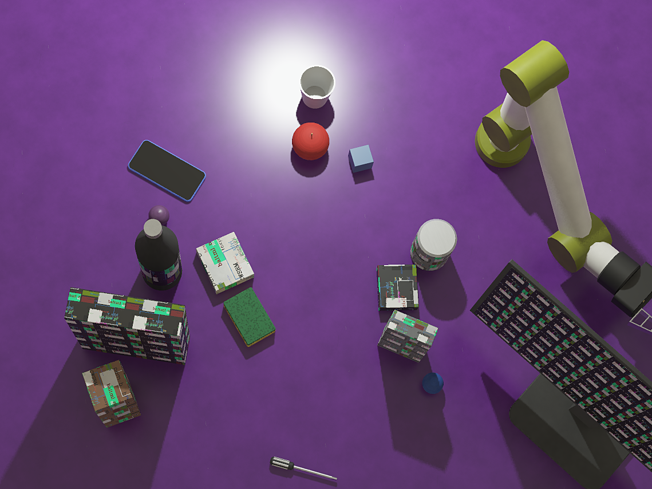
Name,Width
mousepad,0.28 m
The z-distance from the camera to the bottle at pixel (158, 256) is 2.27 m.
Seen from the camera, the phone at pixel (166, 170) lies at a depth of 2.52 m.
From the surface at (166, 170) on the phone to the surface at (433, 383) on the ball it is 0.65 m.
